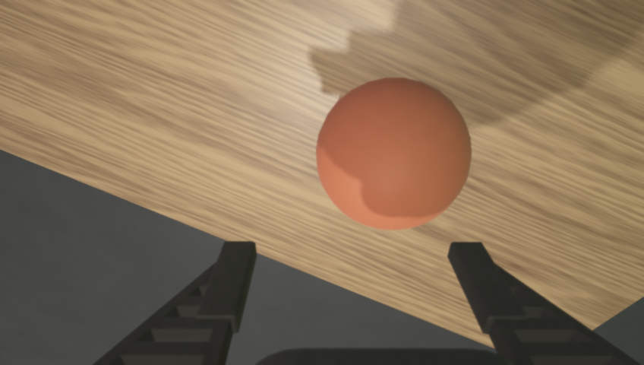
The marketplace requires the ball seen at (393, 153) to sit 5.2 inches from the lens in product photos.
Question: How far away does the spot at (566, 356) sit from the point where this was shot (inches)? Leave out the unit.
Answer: 2.9

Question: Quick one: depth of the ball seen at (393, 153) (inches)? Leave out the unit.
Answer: 4.6

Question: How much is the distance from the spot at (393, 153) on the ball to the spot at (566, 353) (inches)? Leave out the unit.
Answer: 2.8

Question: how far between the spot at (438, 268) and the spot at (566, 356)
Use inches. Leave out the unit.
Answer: 6

